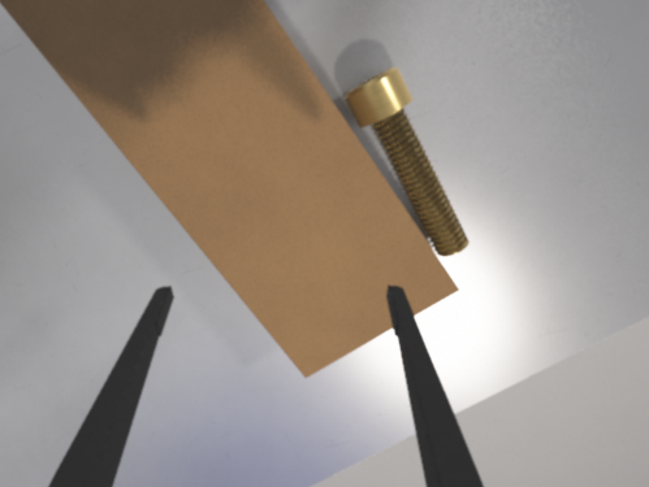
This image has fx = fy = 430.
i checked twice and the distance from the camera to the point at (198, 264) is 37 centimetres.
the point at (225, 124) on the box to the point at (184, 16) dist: 7 centimetres
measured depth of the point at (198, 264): 37 centimetres
